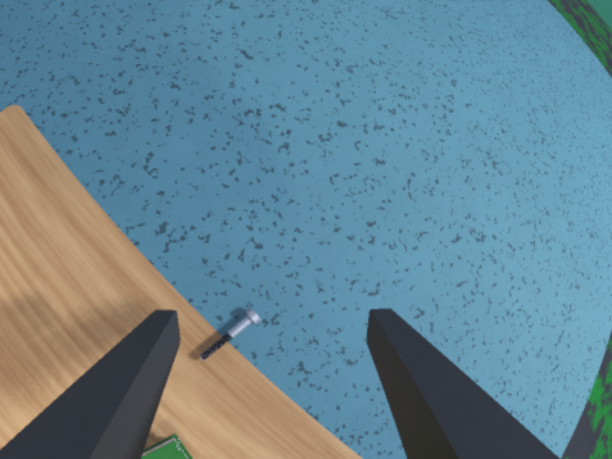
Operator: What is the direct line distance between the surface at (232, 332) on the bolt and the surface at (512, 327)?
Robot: 212 mm
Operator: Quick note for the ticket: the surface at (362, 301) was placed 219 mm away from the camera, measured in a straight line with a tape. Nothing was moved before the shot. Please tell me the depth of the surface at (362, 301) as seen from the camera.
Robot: 219 mm
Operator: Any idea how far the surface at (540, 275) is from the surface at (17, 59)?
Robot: 451 mm
